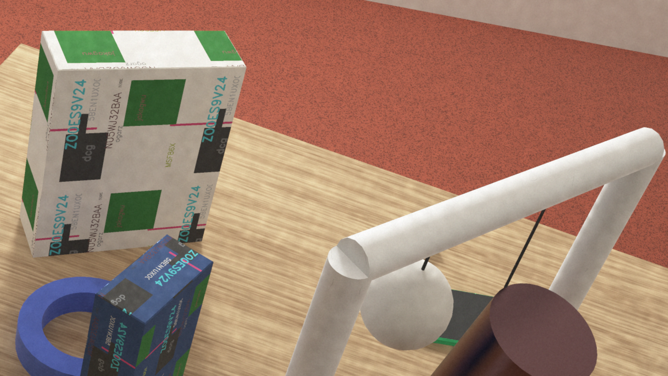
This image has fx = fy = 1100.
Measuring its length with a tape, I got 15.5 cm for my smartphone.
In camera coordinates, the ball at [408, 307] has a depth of 64.1 cm.
